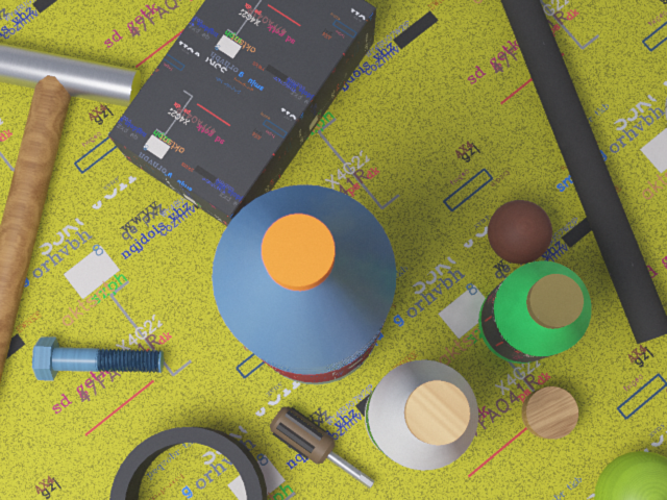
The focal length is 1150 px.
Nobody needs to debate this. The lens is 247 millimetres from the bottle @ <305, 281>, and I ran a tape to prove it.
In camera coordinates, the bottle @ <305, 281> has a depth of 247 millimetres.
